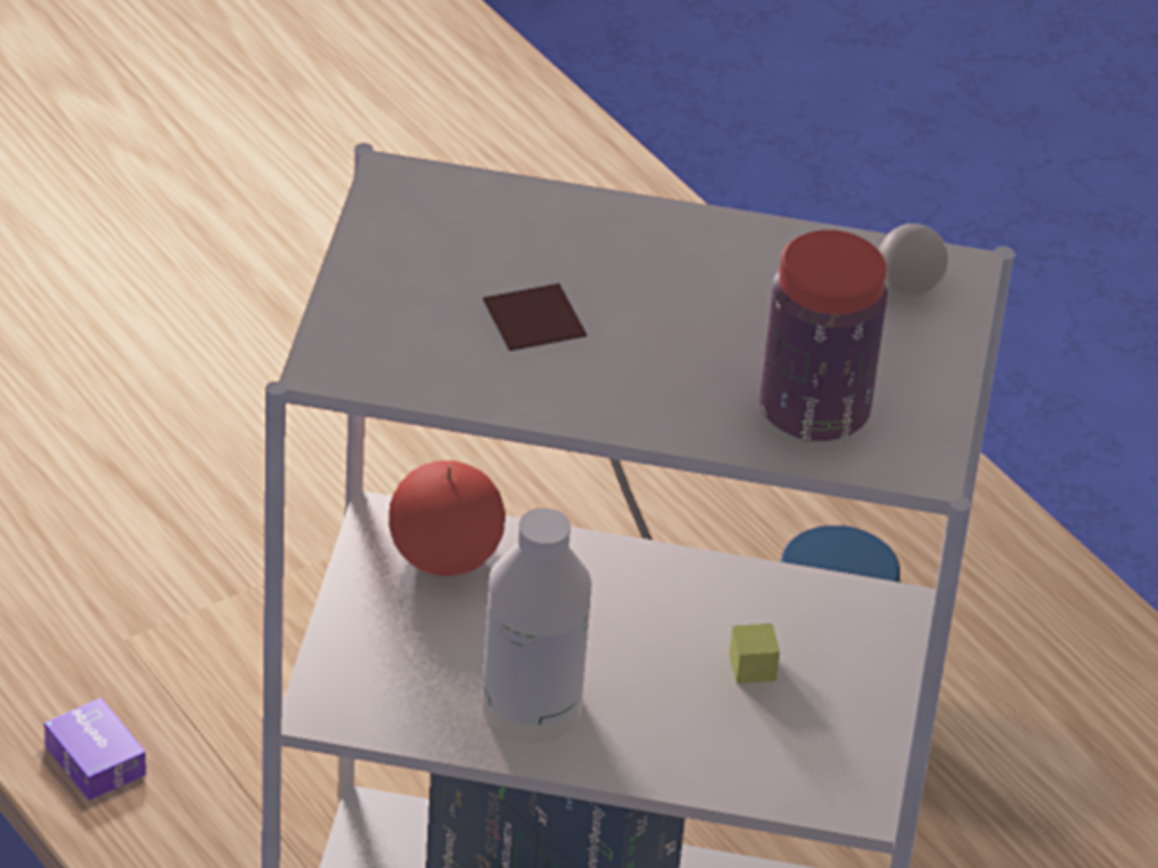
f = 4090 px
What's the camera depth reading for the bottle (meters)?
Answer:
2.37 m
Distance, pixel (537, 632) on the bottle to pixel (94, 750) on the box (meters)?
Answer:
0.5 m
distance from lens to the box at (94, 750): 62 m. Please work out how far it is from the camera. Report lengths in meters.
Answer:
That 62 m doesn't fit this picture. I'd estimate 2.76 m.
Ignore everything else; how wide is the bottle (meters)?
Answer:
0.06 m
